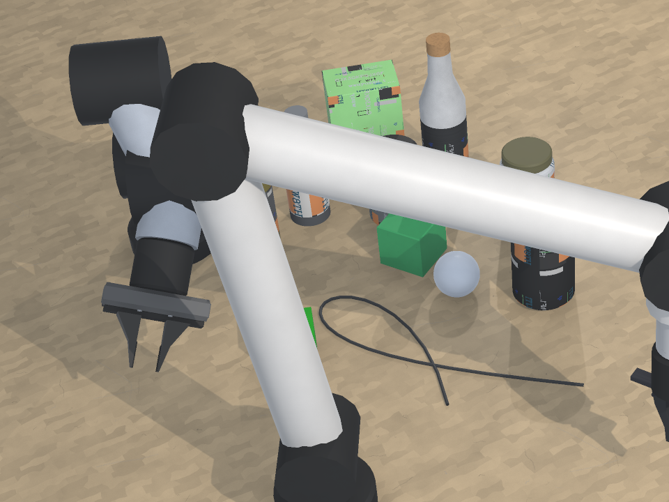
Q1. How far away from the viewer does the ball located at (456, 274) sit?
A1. ~5.9 ft

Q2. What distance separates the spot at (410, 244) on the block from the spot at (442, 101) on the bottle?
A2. ~0.6 ft

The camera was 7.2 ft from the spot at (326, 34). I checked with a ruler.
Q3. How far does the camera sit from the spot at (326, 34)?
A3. 7.2 ft

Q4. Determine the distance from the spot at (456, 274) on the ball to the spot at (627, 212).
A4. ~1.6 ft

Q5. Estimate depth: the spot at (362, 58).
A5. ~7 ft

